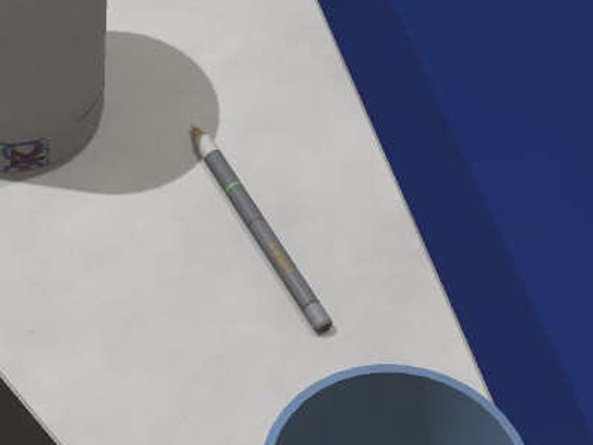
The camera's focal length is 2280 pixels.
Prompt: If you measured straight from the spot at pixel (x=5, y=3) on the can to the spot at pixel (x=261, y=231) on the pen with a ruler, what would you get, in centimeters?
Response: ~13.5 cm.

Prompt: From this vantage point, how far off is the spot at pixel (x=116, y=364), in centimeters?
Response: ~82.6 cm.

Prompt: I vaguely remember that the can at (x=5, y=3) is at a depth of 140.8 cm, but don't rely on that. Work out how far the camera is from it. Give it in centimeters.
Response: ~79.5 cm.

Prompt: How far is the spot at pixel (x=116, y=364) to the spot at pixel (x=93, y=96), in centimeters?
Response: ~10.8 cm.

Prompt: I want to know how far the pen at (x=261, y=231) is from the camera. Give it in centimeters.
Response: ~85.9 cm.

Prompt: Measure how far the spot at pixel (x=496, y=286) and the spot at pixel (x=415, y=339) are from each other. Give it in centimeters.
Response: ~81.7 cm.

